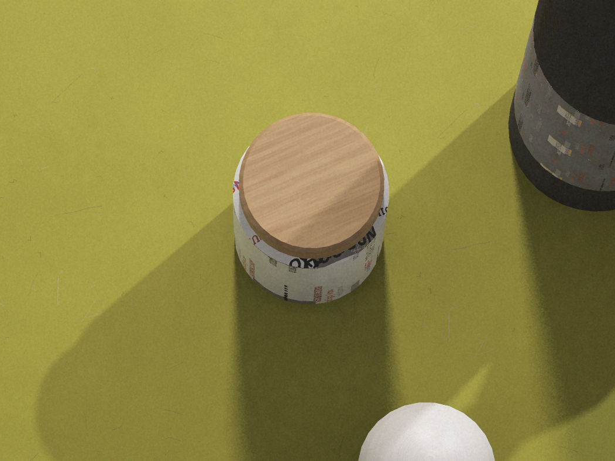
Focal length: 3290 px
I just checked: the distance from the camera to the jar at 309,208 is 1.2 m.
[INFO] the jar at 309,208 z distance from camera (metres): 1.2
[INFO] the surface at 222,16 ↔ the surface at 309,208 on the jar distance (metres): 0.13
